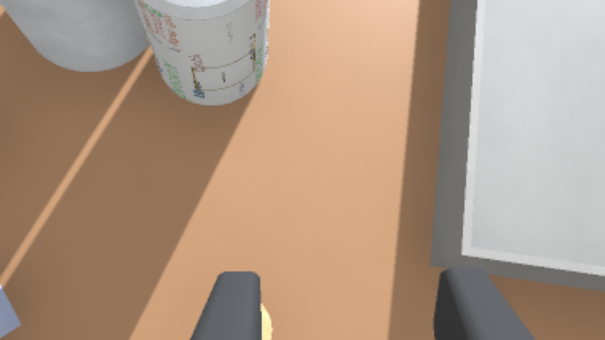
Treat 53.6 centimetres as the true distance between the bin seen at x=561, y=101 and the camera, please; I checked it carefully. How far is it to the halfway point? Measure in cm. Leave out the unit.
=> 26.8
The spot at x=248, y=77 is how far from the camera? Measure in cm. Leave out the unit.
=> 48.5
